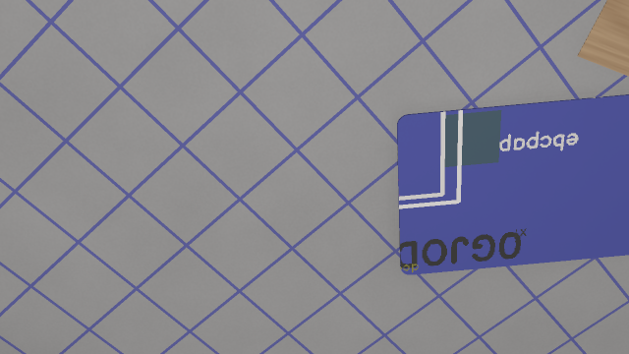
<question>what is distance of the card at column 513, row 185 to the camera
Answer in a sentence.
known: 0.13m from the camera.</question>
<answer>The camera sees the card at column 513, row 185 at a depth of 0.13m.</answer>
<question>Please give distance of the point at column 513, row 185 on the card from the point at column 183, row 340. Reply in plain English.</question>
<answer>Straight-line distance, the point at column 513, row 185 on the card to the point at column 183, row 340: 0.093m.</answer>
